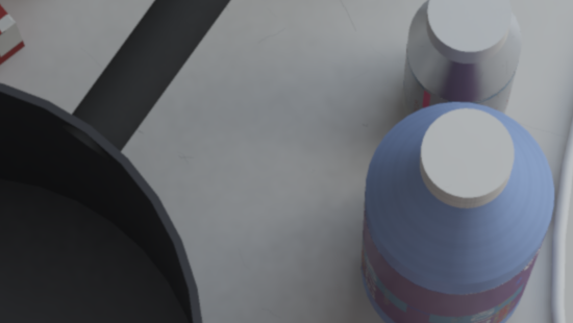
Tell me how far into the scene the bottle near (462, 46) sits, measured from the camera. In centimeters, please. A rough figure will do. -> It's 76 cm away.
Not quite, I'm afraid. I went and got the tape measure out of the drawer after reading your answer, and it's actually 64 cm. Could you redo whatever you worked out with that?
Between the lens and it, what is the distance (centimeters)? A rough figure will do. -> 64 cm.
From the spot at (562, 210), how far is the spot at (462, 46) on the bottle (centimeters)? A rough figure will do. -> Straight line: 9 cm.
